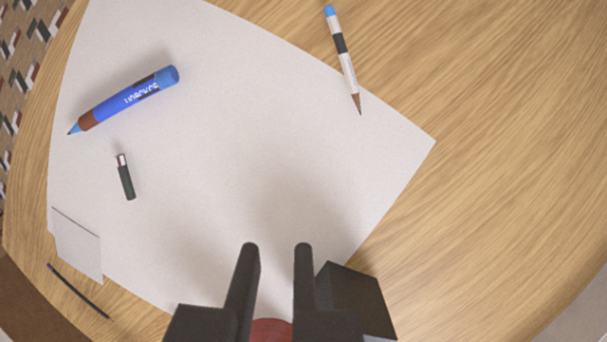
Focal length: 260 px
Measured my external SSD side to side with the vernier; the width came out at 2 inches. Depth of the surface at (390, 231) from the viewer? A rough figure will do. around 9 inches
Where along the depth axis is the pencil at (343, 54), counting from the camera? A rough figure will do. around 7 inches
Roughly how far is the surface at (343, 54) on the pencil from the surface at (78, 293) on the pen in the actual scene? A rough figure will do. around 19 inches
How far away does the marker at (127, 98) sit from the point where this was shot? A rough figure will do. around 7 inches
